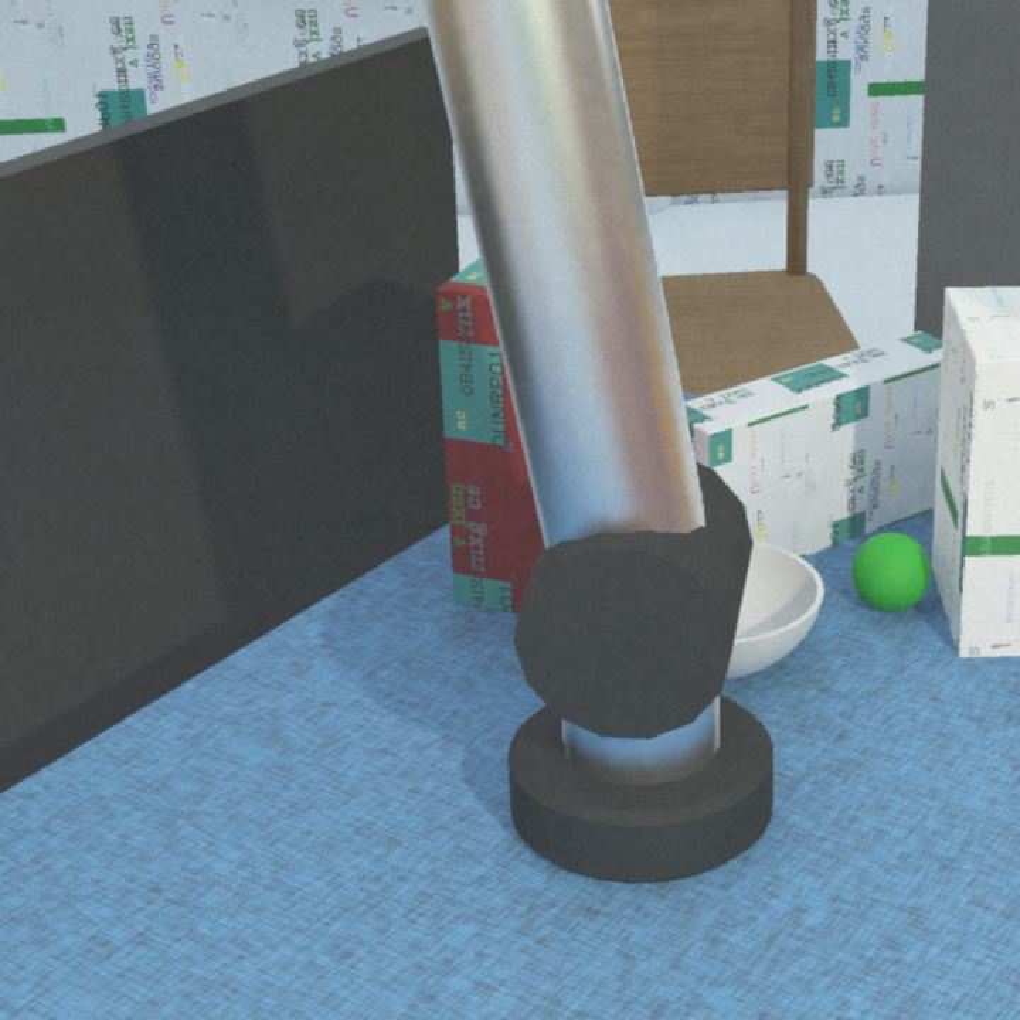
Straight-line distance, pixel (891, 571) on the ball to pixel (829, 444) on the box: 9.2 centimeters.
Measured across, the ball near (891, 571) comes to 3.9 centimeters.
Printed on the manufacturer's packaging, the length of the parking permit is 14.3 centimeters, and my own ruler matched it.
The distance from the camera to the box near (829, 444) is 114.7 centimeters.
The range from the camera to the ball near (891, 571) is 108.7 centimeters.
